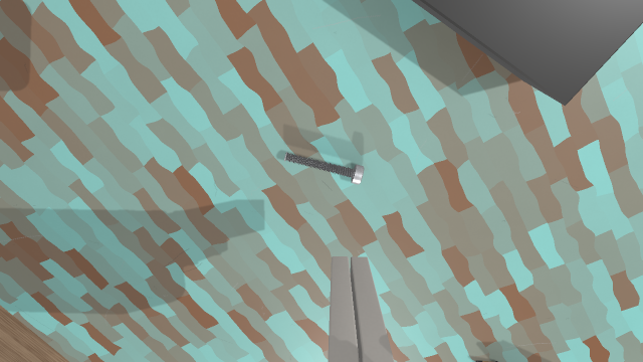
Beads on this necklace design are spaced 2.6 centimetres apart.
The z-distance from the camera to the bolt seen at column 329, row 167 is 20 centimetres.
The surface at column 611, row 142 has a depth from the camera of 19 centimetres.
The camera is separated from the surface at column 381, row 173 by 21 centimetres.
